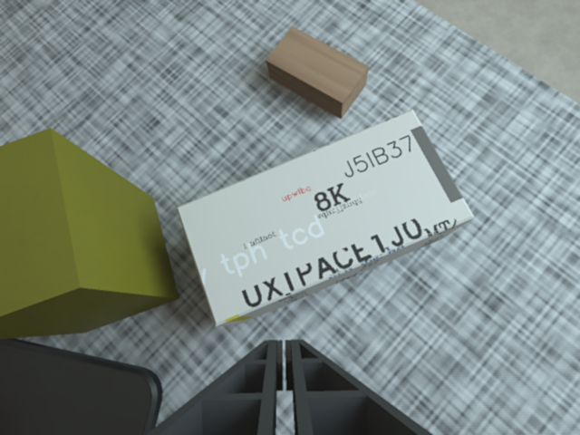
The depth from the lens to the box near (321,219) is 12.7 cm.
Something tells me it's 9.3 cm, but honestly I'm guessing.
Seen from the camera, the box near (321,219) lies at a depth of 12.7 cm.
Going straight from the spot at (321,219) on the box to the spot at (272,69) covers 8.8 cm.
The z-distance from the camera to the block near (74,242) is 10.2 cm.
